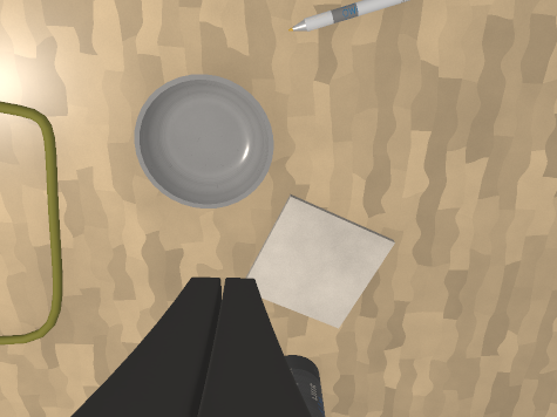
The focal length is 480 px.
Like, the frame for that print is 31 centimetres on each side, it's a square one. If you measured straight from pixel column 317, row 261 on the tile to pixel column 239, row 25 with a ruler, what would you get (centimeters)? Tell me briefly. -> The distance is about 16 centimetres.
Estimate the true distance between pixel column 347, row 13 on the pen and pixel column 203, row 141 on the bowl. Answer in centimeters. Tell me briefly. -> roughly 11.1 centimetres
